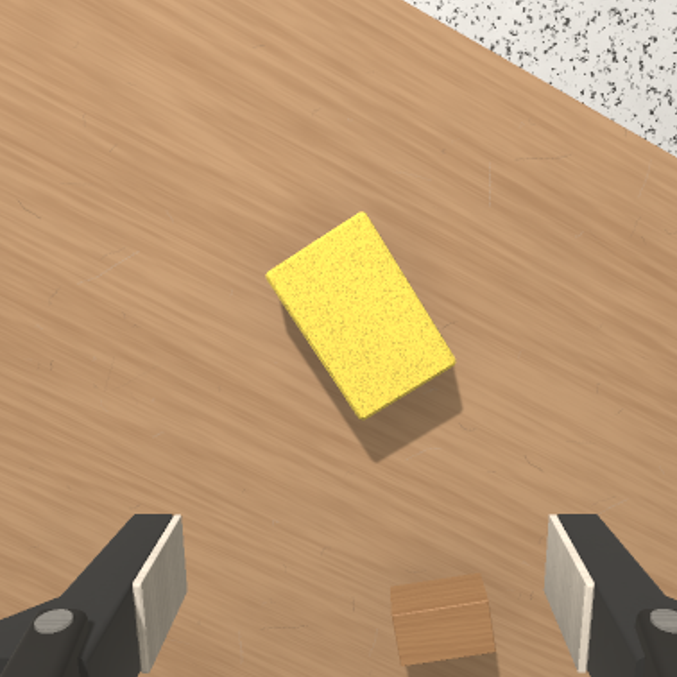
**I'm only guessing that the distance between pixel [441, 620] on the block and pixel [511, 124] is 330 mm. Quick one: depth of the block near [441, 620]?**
I'd say 416 mm.

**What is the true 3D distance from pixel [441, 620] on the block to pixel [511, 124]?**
approx 294 mm

